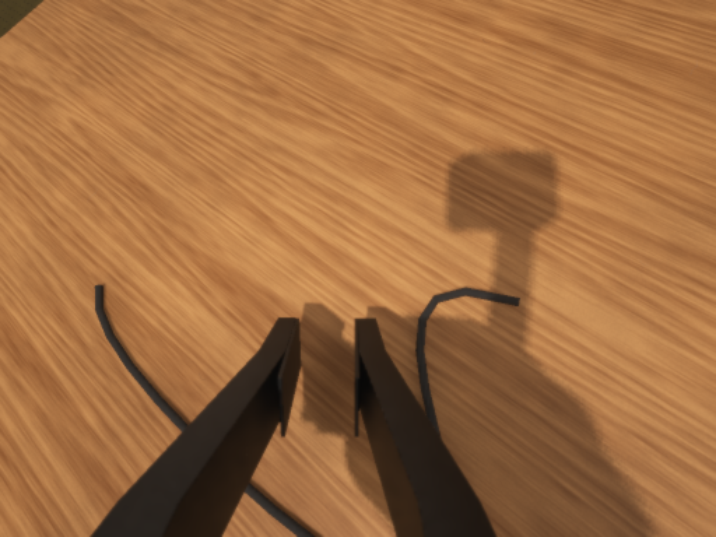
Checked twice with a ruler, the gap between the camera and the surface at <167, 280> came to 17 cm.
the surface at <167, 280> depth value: 17 cm.
